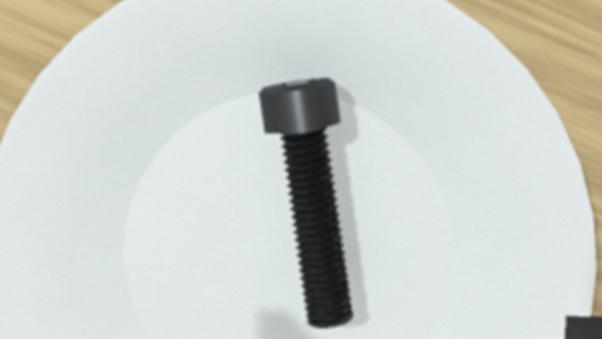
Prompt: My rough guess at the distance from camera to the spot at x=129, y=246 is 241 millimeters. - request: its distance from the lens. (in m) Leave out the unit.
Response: 0.286

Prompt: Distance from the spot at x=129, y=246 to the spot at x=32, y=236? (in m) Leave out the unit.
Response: 0.032

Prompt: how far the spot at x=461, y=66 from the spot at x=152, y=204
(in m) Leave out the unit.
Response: 0.114

